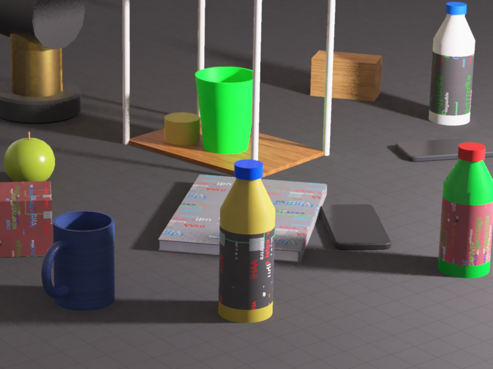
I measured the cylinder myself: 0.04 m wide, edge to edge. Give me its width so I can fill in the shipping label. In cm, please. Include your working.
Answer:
Physical size: about 4.0 cm (from the question)
Answer: 4.0 cm
